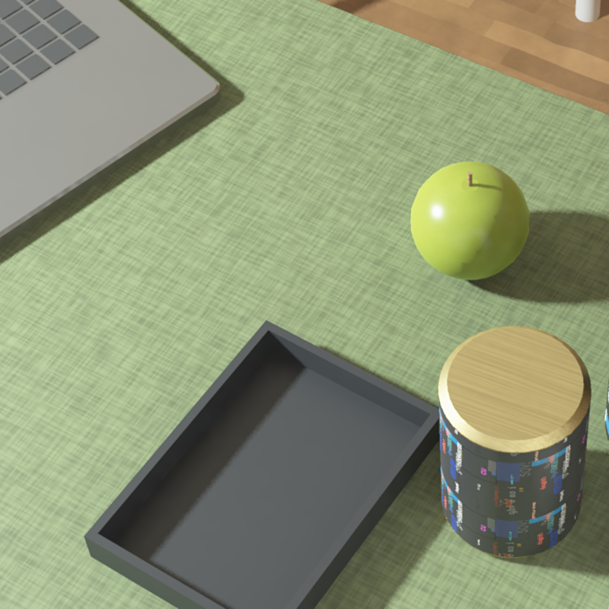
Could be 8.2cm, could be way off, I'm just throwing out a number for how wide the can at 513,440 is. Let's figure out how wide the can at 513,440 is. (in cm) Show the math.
Depth ≈ 89.9 cm
Opposite edges: (440, 441), (586, 441)
Size in pixels = 586 - 440 = 146 px
Focal length ≈ 1840 px
Actual size = depth * size in pixels / focal length = 89.9 * 146 / 1840 = 7.1 cm
